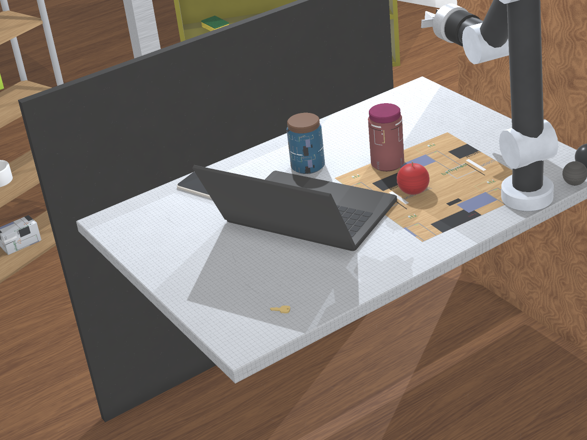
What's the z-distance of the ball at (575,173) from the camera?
7.3 ft.

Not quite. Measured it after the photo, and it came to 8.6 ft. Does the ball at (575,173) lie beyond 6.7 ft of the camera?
Yes.

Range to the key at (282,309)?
7.7 ft.

